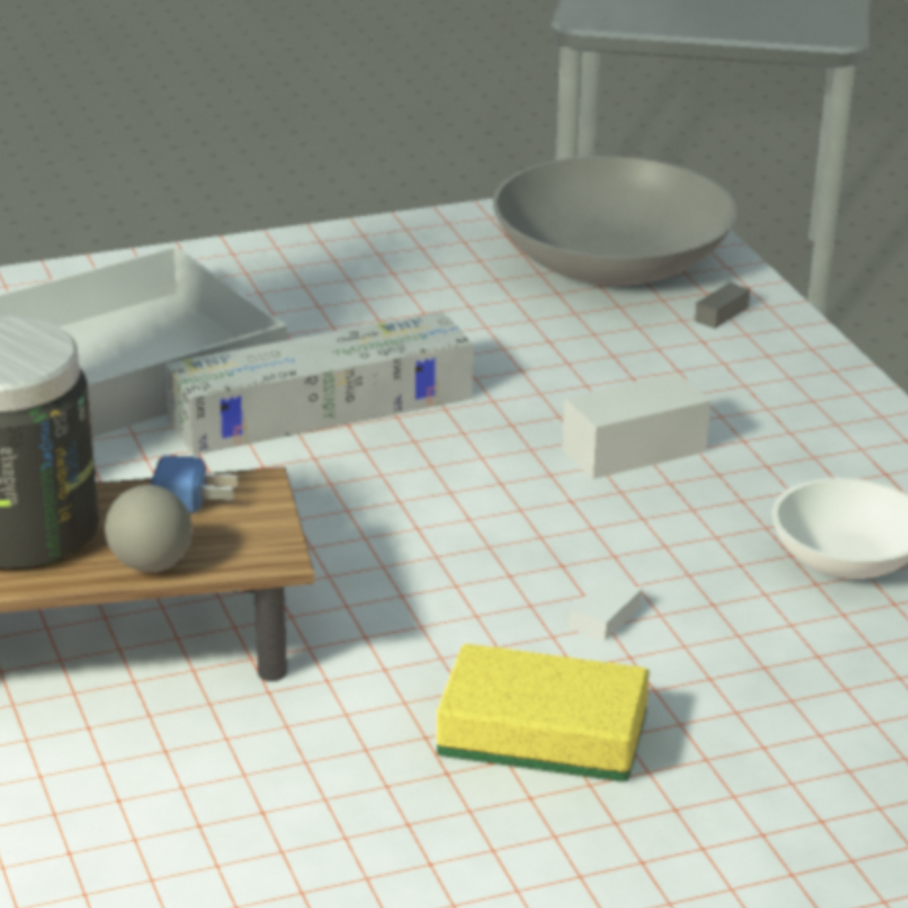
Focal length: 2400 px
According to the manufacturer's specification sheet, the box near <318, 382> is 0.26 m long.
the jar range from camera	1.566 m
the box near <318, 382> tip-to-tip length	0.26 m
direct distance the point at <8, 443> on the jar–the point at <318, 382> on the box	0.44 m
